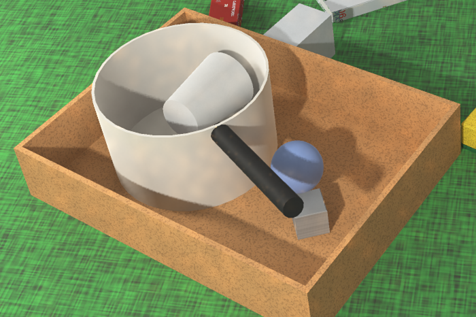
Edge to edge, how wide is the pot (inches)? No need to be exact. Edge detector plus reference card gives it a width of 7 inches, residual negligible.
7 inches.

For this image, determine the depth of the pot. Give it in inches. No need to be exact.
41 inches.

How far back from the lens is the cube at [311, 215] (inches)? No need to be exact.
40 inches.

